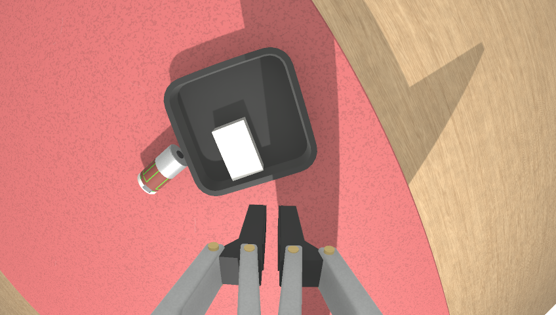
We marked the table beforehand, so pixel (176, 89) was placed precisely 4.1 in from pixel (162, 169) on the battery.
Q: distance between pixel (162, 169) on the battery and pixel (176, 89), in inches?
4.1
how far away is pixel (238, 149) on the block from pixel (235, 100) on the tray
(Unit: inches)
2.5
